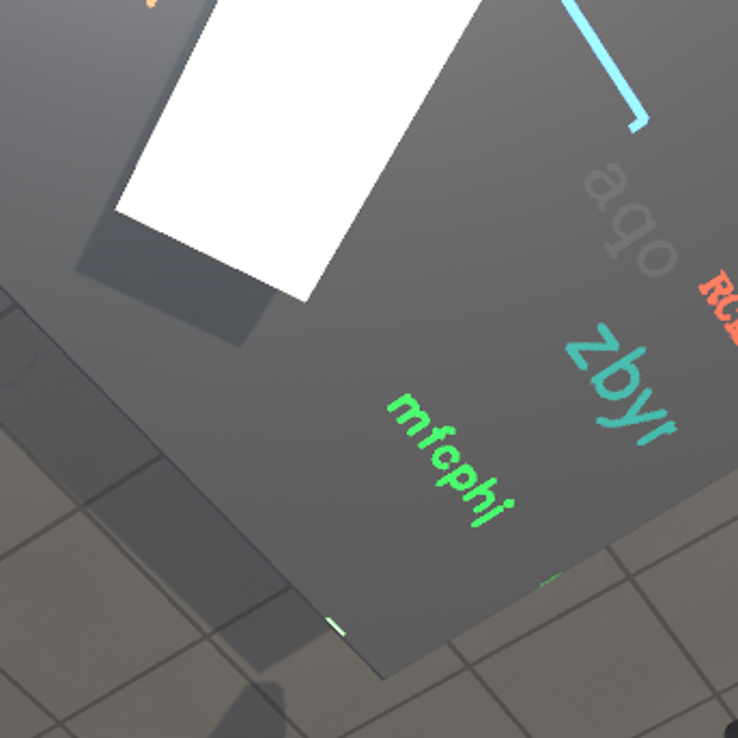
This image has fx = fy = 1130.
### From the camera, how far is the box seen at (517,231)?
128 mm

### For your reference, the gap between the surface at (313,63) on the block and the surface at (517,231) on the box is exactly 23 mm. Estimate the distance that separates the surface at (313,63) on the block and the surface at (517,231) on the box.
23 mm

